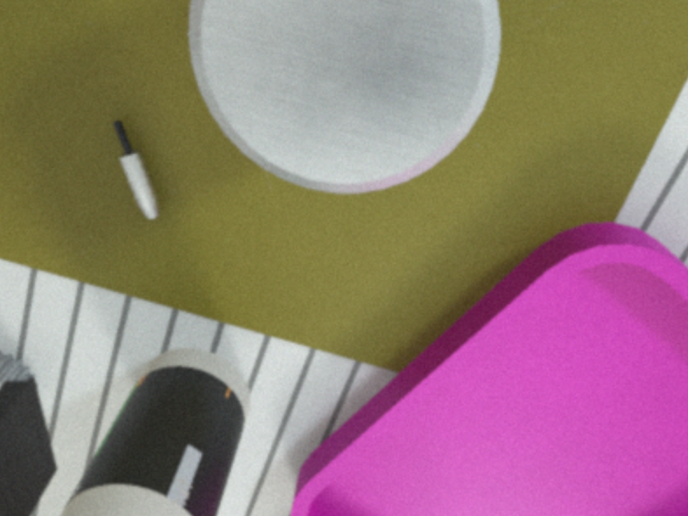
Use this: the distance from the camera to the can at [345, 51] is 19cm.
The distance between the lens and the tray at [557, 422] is 39cm.
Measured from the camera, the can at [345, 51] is 19cm away.
